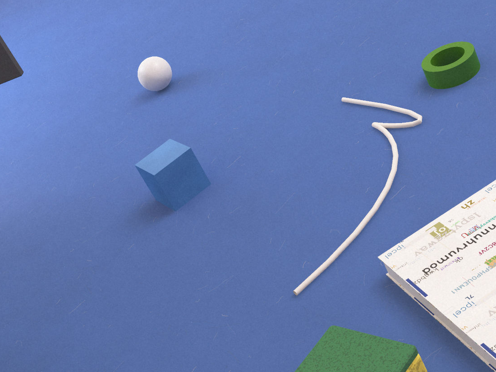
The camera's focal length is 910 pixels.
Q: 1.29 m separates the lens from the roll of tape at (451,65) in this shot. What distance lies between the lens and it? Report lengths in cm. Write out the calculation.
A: Distance from the camera = 129.0 cm, as given
There's nothing to calculate: the depth is 129.0 cm.
